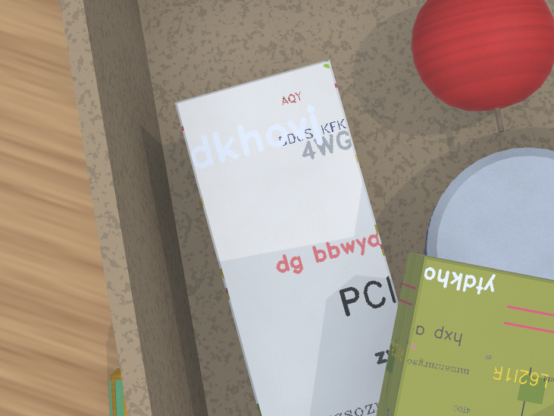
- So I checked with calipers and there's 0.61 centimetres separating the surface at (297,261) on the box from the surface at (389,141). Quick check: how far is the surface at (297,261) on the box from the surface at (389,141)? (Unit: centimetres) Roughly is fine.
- It looks closer to 11 centimetres, so I'd double-check that 0.61 centimetres.
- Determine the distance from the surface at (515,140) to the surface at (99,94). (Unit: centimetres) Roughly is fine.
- 23 centimetres.
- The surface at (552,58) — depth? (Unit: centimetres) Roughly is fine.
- 66 centimetres.
